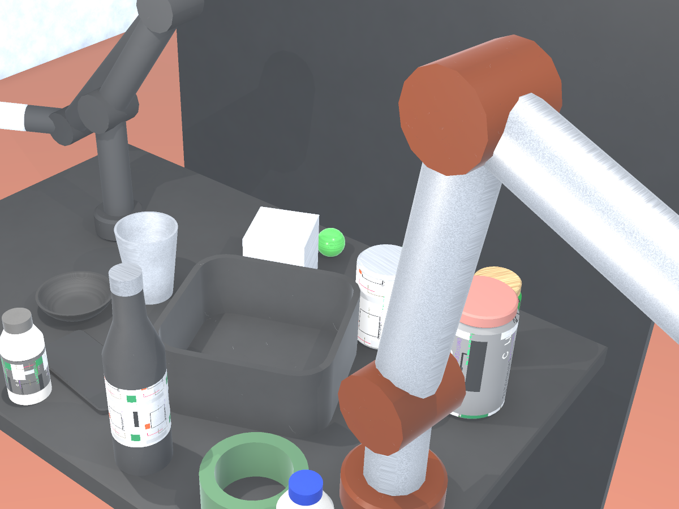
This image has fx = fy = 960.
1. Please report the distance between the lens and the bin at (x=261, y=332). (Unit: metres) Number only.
1.173
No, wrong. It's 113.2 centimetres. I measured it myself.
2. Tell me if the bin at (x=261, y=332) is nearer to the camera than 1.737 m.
yes
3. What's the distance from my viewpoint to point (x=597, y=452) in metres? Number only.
1.401
